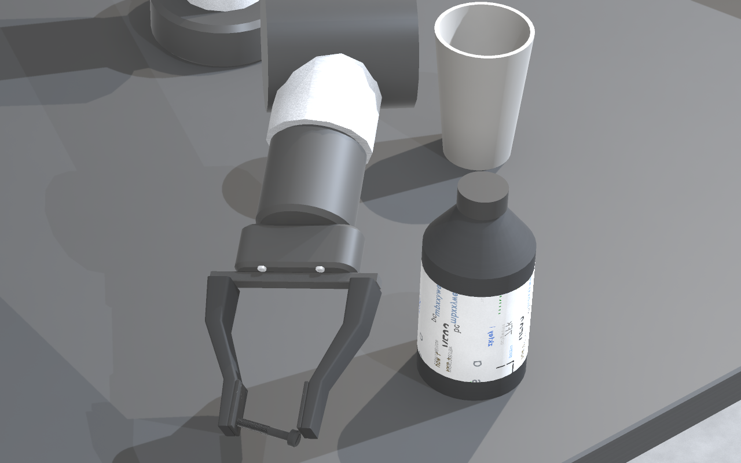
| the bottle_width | 0.07 m. |
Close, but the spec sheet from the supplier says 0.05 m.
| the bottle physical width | 0.05 m. |
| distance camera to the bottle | 1.13 m. |
